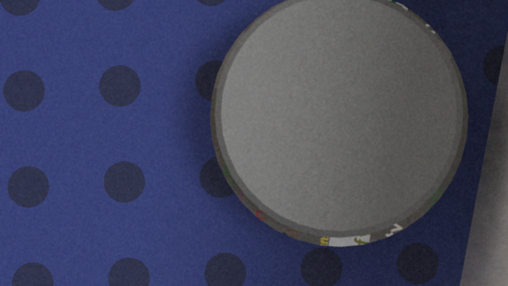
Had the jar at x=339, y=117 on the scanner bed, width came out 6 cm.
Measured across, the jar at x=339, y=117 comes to 6 cm.
